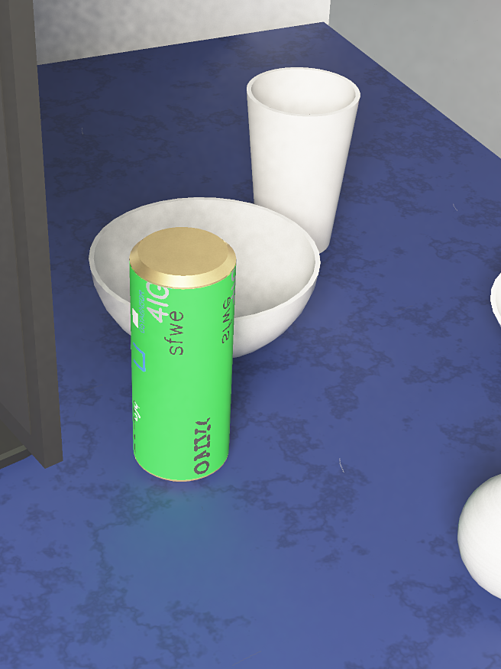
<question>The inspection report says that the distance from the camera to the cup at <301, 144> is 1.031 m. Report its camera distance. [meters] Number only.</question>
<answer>1.031</answer>
